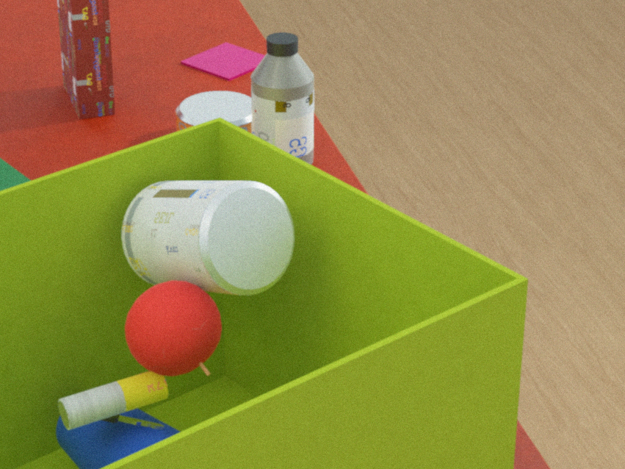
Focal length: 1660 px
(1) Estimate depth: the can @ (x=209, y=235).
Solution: about 1053 mm
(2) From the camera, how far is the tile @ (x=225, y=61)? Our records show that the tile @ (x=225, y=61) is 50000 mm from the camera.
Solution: 50000 mm can't be right. It looks like about 1842 mm.
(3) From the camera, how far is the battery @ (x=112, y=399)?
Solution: about 1076 mm
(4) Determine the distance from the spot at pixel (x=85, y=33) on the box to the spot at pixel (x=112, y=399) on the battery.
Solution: about 678 mm
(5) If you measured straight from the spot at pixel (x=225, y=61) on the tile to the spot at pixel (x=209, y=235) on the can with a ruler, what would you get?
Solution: about 812 mm
